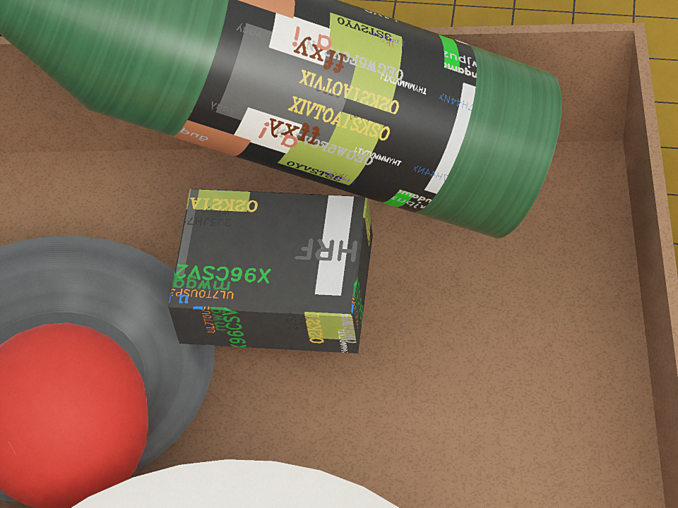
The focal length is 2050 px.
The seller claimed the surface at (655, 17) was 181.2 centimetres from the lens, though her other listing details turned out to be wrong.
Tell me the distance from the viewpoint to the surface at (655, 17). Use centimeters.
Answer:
104.4
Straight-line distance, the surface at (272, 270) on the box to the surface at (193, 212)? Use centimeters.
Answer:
4.7
